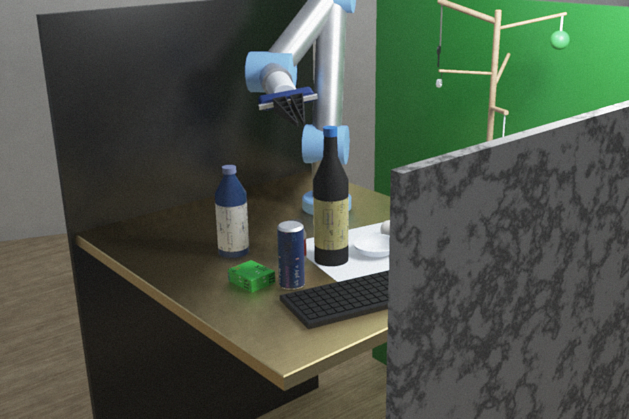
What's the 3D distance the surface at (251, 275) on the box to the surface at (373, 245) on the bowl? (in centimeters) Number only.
33
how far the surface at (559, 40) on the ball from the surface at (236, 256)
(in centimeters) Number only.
87
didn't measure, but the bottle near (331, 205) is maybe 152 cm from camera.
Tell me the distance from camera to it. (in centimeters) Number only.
159
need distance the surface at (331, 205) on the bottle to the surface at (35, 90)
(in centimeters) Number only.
254
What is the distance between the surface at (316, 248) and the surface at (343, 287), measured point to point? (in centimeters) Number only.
16
